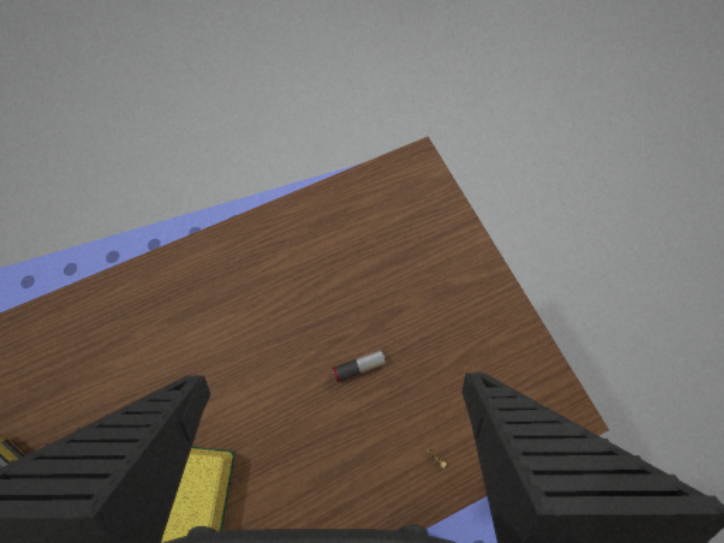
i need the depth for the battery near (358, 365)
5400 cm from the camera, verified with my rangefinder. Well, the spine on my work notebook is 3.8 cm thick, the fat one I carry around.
Roughly 33 cm. The 5400 cm figure must have the wrong number or unit.
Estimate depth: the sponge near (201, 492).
28.8 cm
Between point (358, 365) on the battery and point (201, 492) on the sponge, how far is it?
16.5 cm
